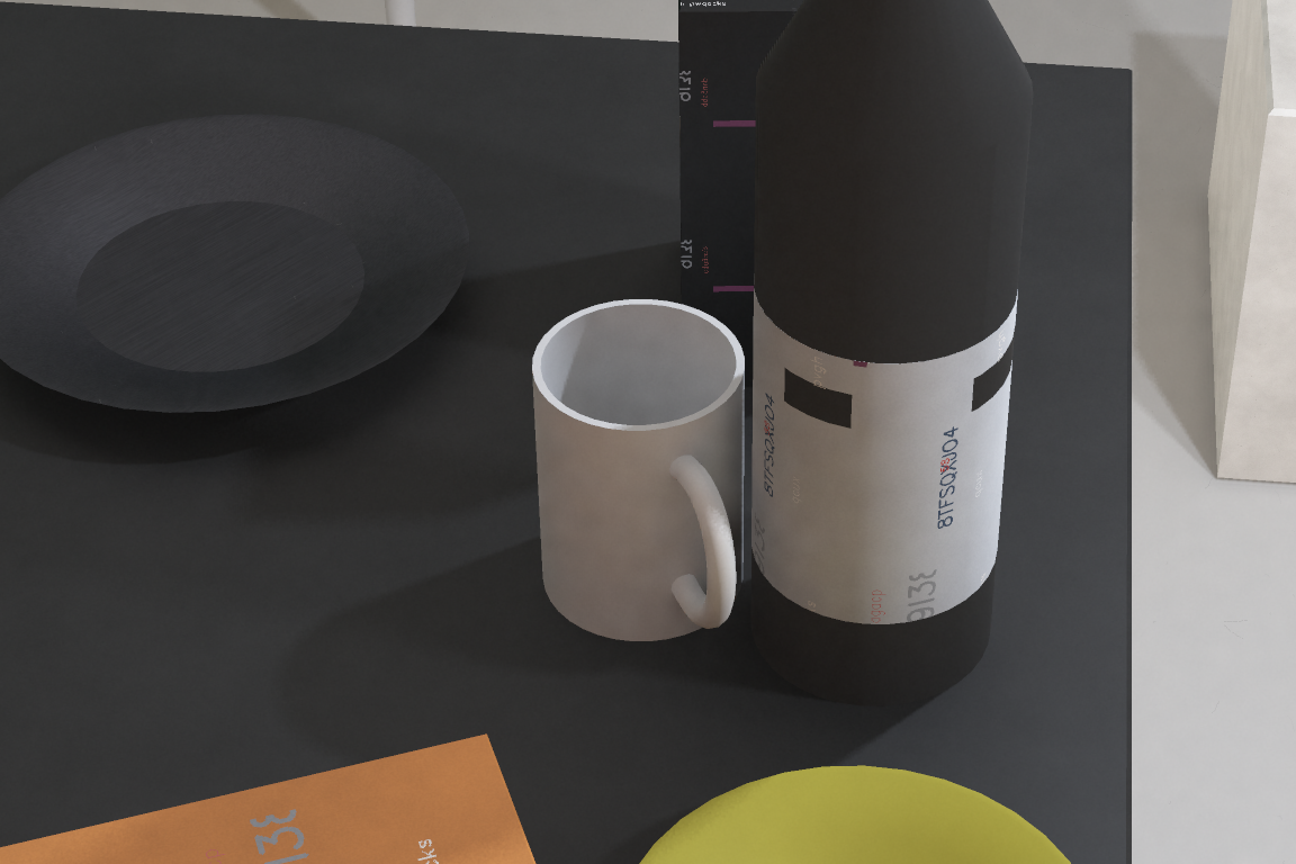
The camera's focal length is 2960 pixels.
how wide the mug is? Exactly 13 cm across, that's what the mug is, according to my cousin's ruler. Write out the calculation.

Real span = 13.0 cm (from the question)
No estimate is needed, so the answer is 13.0 cm.
